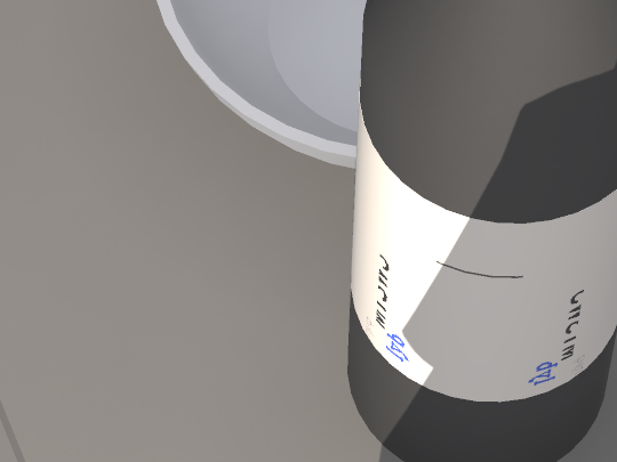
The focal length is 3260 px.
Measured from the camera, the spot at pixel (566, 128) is 61.3 cm away.
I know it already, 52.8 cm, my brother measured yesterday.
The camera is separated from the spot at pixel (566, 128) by 52.8 cm.
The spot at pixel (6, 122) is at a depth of 67.5 cm.
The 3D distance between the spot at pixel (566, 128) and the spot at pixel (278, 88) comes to 15.3 cm.
